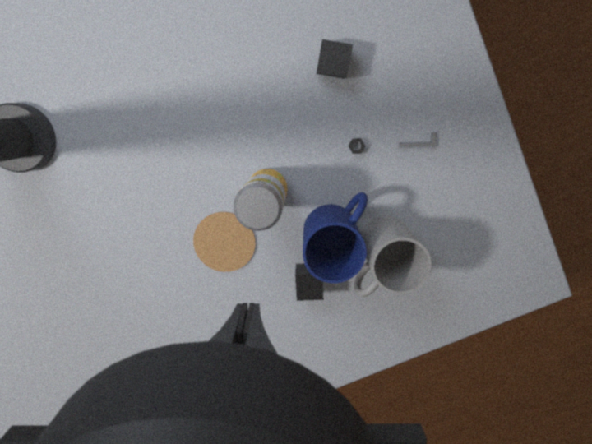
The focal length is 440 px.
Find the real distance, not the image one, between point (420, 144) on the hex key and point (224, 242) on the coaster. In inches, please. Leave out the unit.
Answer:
11.6
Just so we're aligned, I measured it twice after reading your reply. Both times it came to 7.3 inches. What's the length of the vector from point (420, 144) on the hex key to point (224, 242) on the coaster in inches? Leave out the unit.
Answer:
7.3
